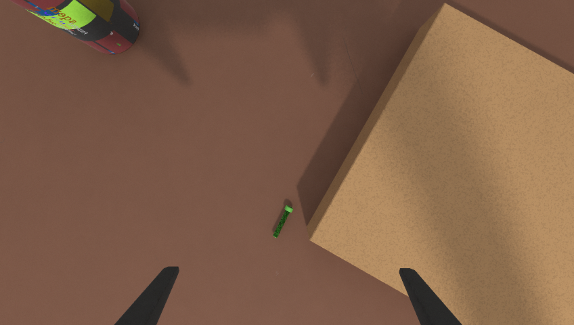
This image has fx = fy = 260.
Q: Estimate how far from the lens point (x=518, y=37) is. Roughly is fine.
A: 10 in
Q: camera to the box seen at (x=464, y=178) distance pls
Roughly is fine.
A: 8 in
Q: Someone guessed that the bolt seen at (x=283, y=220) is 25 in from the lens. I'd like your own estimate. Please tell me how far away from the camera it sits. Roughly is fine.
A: 10 in
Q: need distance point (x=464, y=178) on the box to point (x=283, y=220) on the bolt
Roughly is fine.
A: 6 in
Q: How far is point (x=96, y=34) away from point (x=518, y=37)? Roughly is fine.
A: 15 in
